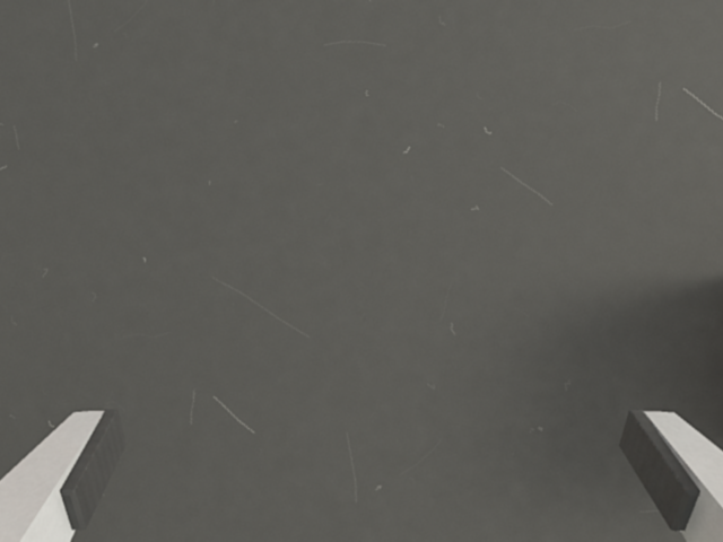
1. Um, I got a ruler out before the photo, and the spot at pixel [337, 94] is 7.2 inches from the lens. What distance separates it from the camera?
7.2 inches, as you mentioned.
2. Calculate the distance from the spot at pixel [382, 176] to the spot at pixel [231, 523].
It comes to 4.9 inches.
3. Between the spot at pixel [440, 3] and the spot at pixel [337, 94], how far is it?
1.7 inches
